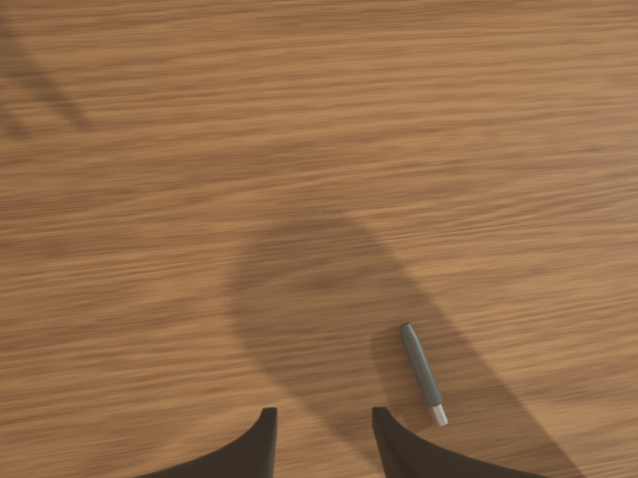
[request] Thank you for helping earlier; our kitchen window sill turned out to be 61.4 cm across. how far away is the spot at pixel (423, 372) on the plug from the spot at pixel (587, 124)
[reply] 16.5 cm
